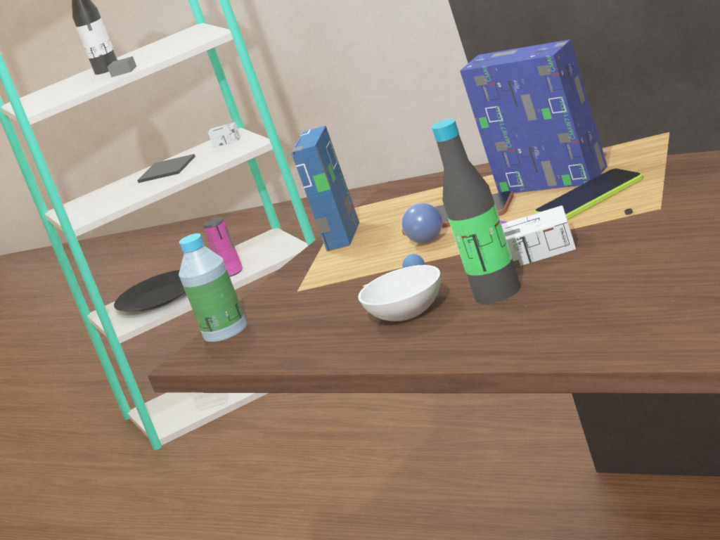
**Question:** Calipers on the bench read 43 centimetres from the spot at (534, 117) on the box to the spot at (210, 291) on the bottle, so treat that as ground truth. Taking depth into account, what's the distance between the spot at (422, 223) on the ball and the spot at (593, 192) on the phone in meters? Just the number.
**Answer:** 0.2

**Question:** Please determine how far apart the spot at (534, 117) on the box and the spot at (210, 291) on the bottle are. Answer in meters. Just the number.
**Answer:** 0.43

